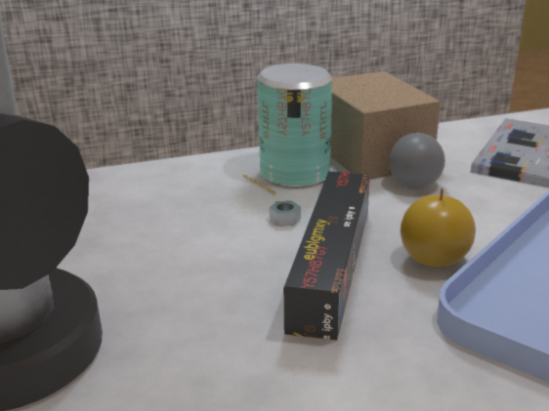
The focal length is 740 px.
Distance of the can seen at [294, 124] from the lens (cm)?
It's 72.8 cm away.
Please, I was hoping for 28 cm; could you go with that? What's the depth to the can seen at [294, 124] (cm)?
The camera is 72.8 cm from the can seen at [294, 124].
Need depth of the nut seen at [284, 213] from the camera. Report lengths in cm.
Estimated at 68.4 cm.
